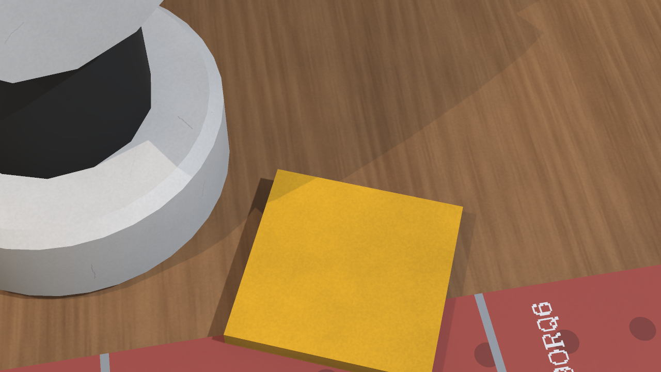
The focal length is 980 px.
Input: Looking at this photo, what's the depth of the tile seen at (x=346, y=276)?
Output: Depth: 0.296 m.
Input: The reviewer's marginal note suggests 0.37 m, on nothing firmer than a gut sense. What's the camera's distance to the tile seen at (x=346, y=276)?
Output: 0.296 m or so.
